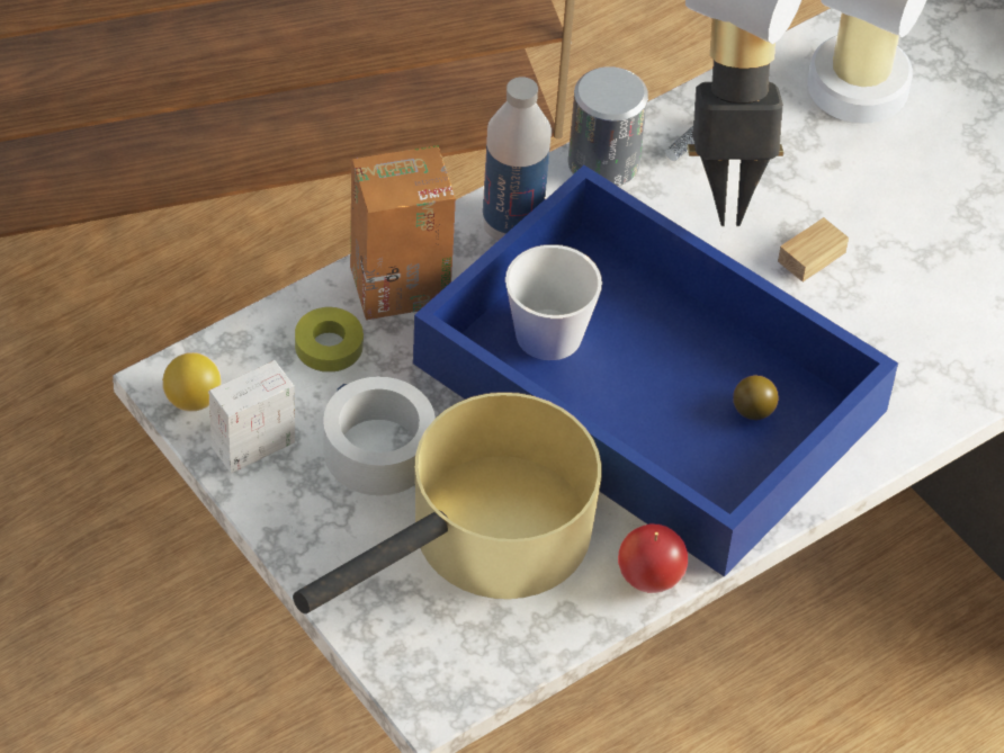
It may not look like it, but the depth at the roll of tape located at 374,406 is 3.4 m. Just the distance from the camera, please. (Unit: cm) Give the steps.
Depth ≈ 340.0 cm (from the question)
Answer: 340.0 cm
